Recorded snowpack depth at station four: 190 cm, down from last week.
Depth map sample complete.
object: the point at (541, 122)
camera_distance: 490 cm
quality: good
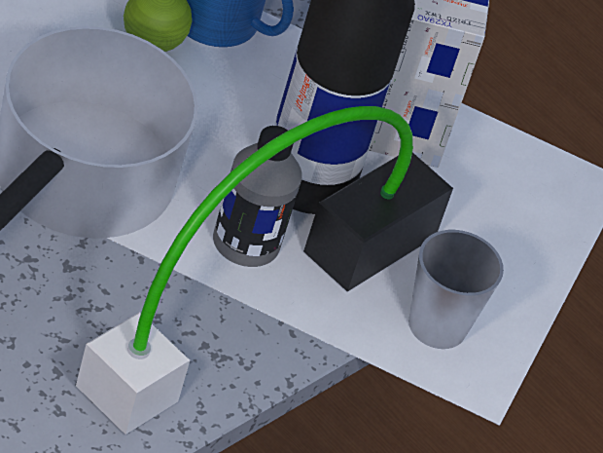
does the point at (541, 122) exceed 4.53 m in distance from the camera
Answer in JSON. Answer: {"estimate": true}
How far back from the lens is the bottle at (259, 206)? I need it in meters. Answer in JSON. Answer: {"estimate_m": 3.2}
